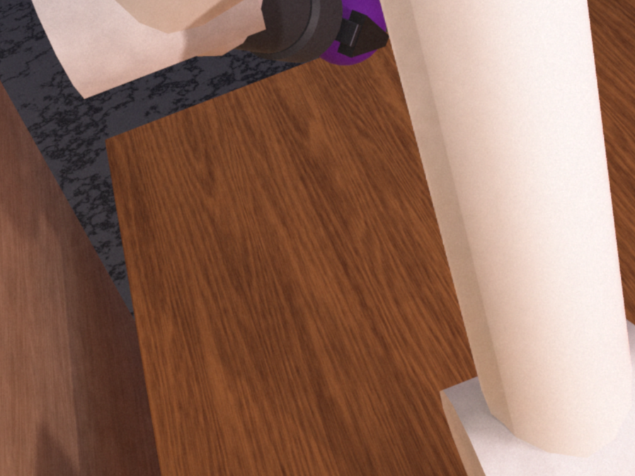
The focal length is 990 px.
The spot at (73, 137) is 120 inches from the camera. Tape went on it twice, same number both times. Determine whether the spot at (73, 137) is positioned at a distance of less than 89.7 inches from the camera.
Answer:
no
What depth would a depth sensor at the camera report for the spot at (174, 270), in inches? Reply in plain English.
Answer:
Depth: 48 inches.
